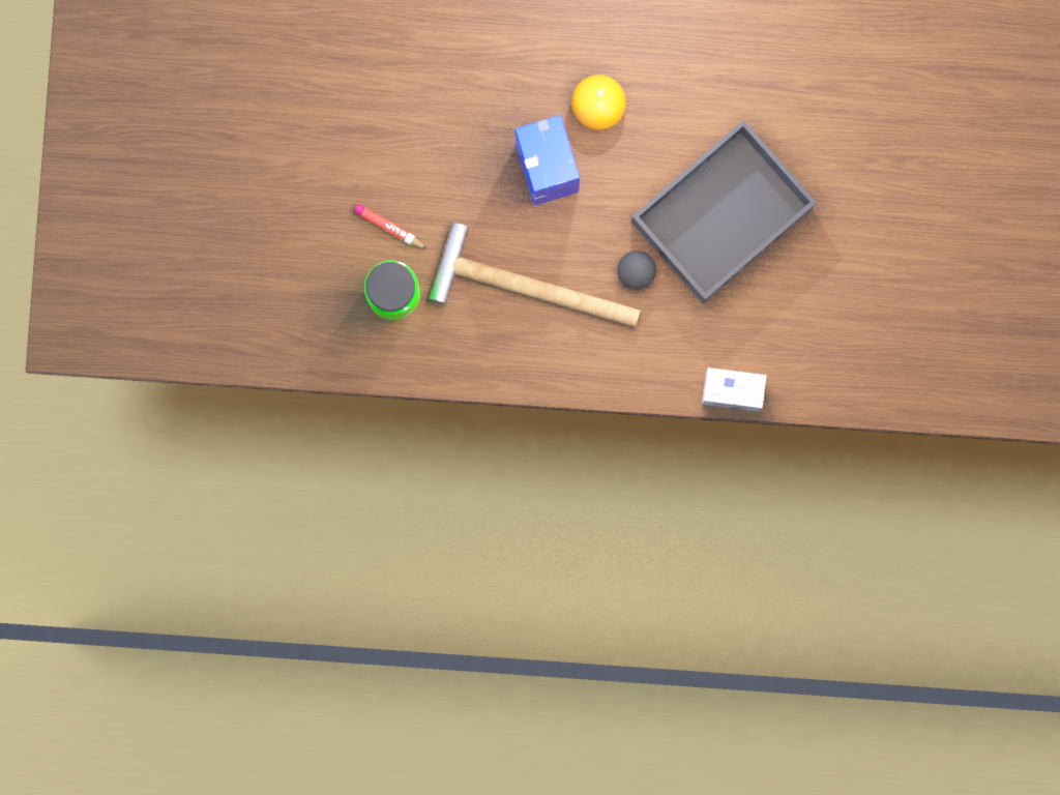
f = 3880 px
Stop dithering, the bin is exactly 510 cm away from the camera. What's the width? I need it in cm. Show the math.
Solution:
Distance from the camera = 510.0 cm (from the question)
Edge pixels: (666, 261), (780, 162)
Apparent size = √((780 − 666)² + (261 − 162)²) = 151 px
True size = distance from the camera × apparent size ÷ focal length = 510.0 × 151 ÷ 3880 = 19.8 cm
